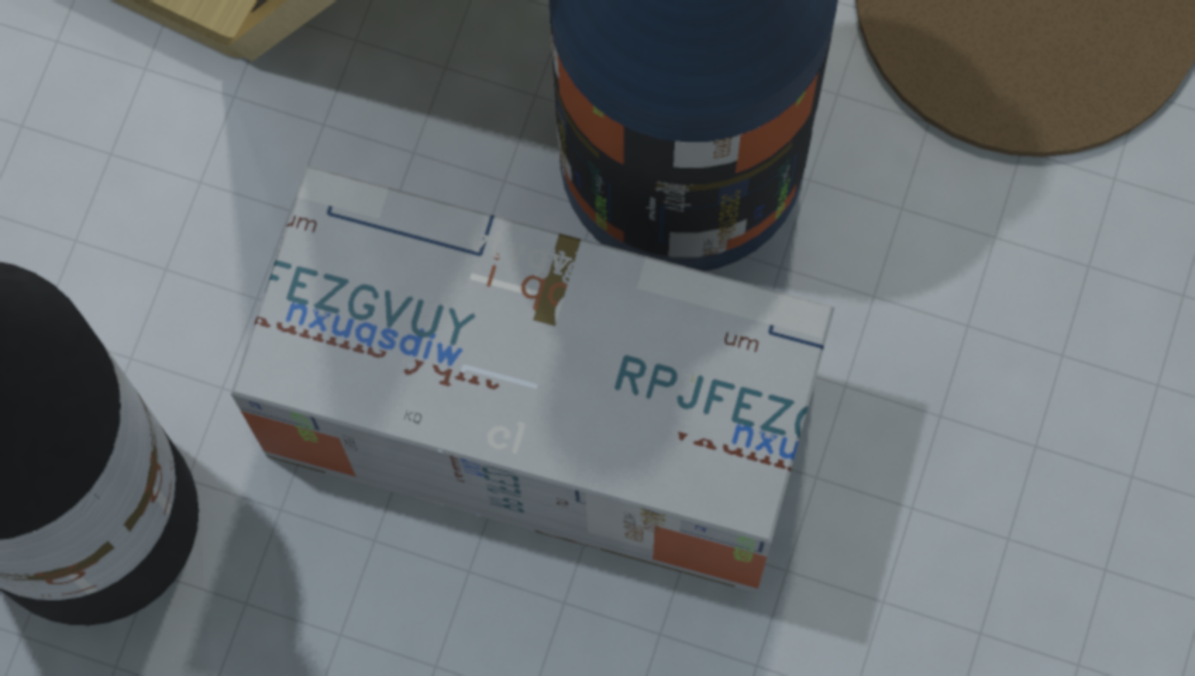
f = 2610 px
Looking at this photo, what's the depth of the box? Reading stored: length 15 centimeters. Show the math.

True span = 15.0 cm (from the question)
Endpoints: (261, 304), (795, 450)
Apparent span = sqrt((795 - 261)^2 + (450 - 304)^2) = 554 px
Depth = focal length * true span / apparent span = 2610 * 15.0 / 554 = 70.7 cm
